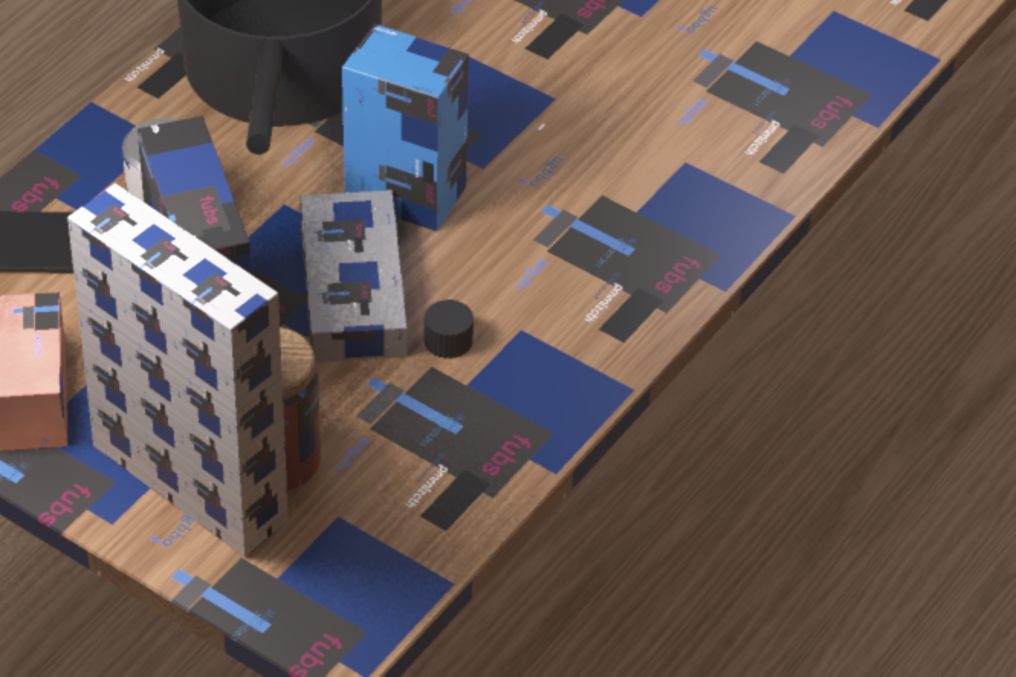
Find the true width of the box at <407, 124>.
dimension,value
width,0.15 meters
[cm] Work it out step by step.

Physical span = 15.0 cm (from the question)
Answer: 15.0 cm
